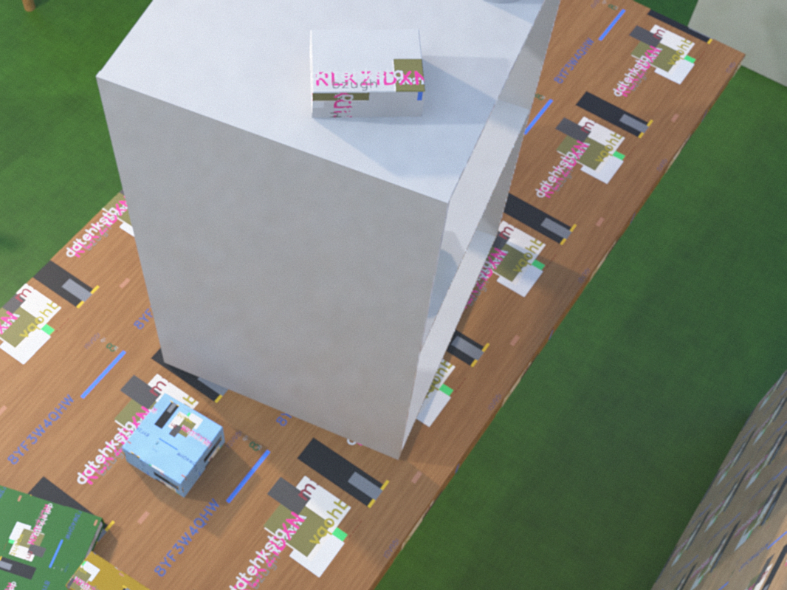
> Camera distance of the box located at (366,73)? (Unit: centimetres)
I'd say 87.4 cm.
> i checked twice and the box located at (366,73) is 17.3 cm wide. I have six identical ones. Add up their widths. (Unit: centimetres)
That would be 103.8 cm.
